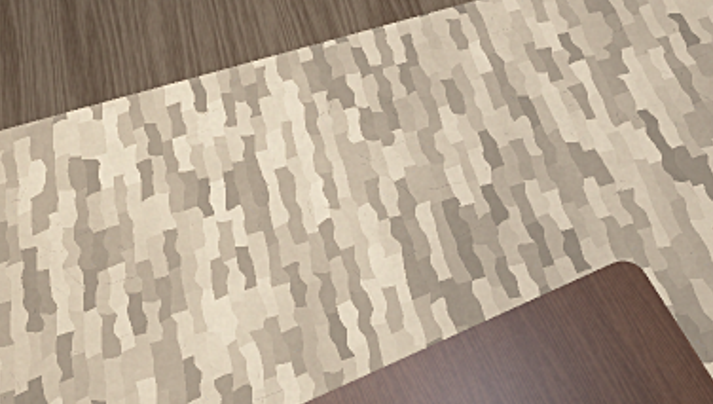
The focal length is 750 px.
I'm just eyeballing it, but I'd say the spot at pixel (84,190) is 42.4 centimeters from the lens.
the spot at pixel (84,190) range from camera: 62.6 centimeters
